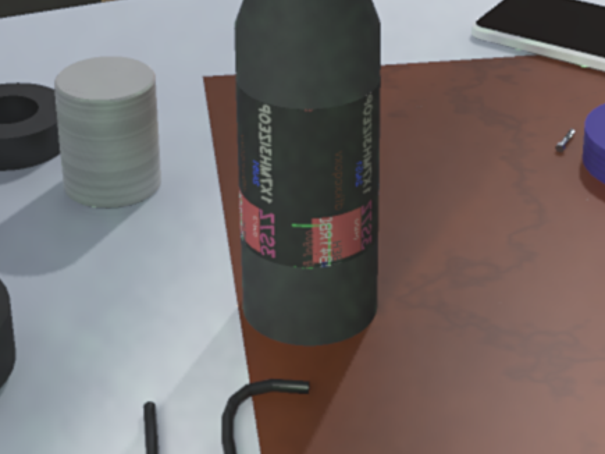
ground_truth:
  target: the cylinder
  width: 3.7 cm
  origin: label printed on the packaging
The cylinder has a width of 3.7 cm.
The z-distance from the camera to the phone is 73.7 cm.
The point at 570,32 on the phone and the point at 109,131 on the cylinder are 24.1 cm apart.
